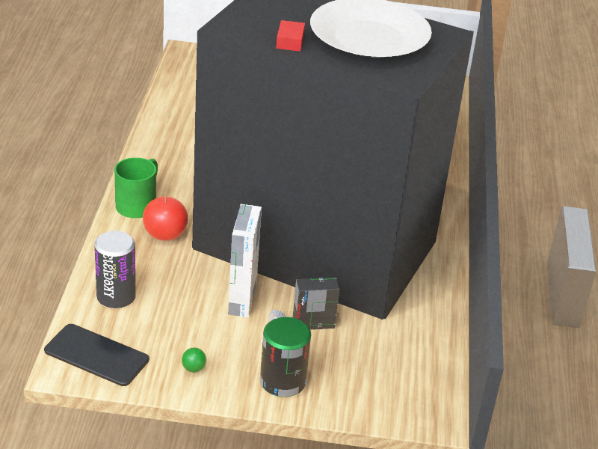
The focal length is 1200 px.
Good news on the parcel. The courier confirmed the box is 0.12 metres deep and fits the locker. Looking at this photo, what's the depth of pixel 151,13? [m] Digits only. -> 4.56
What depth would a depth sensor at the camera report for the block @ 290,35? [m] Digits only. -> 1.87
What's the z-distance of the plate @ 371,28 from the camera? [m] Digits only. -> 1.94
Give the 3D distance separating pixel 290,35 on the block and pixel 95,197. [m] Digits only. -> 1.87
